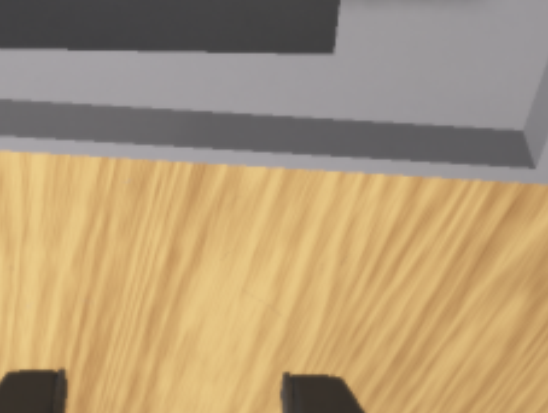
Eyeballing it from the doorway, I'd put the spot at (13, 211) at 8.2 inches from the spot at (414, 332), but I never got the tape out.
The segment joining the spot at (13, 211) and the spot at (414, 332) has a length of 5.6 inches.
